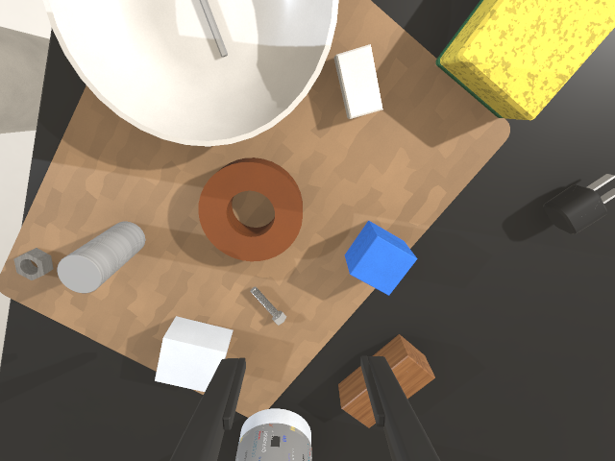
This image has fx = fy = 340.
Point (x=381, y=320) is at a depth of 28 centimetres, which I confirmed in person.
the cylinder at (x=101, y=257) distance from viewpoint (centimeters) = 20
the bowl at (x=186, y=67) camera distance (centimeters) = 20.8
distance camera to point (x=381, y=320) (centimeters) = 28
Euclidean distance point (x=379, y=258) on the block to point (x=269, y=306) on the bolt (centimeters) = 9.6
